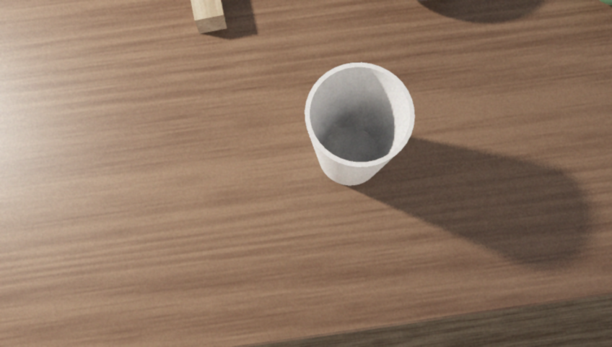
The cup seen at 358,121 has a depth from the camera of 528 millimeters.
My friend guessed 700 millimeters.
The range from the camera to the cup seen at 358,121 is 528 millimeters.
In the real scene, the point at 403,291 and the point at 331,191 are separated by 95 millimeters, point to point.
